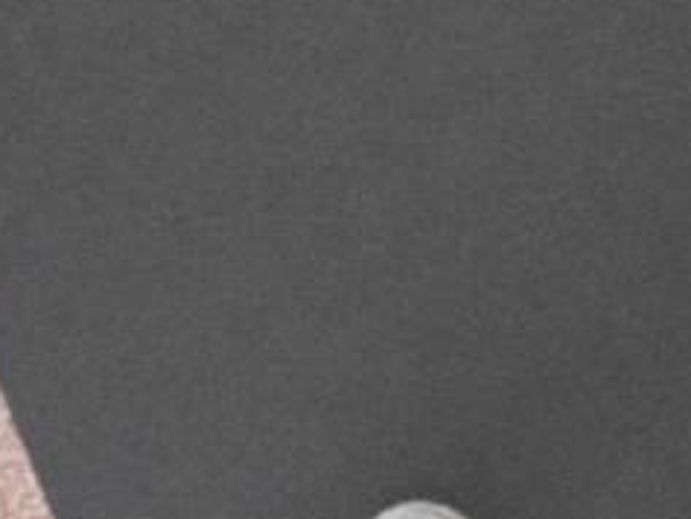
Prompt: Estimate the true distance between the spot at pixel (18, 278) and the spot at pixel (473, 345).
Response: 22.7 cm

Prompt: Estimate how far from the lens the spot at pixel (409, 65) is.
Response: 53.9 cm

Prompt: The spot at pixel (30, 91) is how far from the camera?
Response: 57.7 cm

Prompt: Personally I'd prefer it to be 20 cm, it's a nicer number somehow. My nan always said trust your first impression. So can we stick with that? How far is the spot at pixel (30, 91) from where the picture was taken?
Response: 57.7 cm

